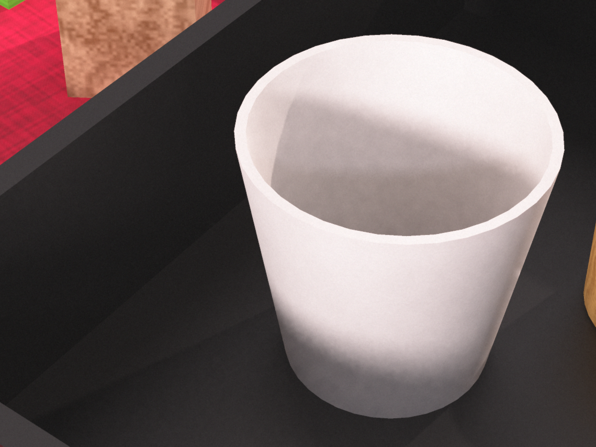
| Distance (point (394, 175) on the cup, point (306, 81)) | 45 millimetres |
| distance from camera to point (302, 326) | 417 millimetres |
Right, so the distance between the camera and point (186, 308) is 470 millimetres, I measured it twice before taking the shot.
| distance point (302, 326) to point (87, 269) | 70 millimetres |
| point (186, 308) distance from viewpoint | 470 millimetres |
